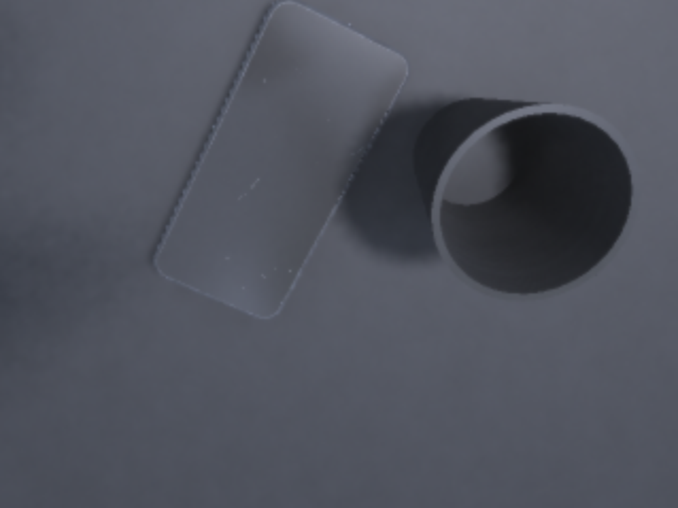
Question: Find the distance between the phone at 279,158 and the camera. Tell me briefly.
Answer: Roughly 35.4cm.

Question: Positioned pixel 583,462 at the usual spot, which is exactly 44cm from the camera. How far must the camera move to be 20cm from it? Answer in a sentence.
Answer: It works out to 24cm.

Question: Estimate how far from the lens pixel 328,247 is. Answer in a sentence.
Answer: That's 37.9cm.

